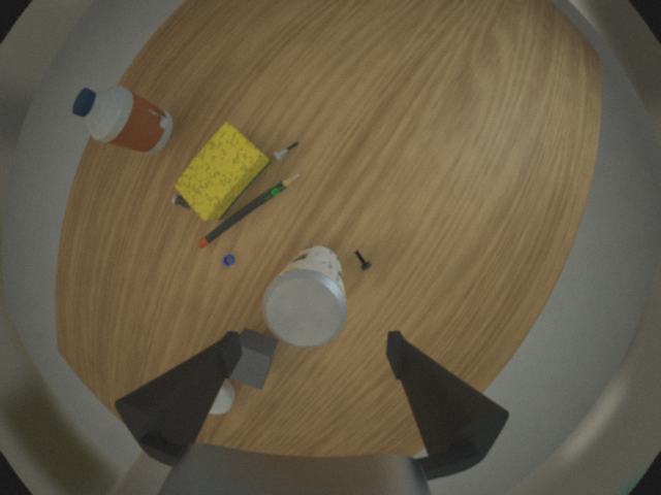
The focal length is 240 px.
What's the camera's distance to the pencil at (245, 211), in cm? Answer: 25.6 centimetres
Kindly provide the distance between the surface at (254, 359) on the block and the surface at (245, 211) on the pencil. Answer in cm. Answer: 16.7 centimetres
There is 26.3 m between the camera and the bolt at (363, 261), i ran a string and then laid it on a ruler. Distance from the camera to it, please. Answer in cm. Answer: I think there's been a mix-up: it looks like 26.3 centimetres, not 26.3 m.
